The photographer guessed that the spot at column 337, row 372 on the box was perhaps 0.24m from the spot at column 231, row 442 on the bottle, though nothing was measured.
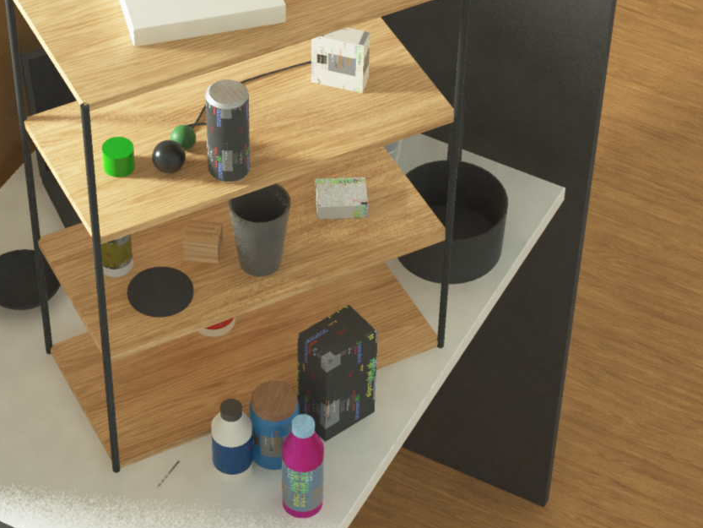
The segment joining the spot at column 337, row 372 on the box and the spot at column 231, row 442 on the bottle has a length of 0.17m.
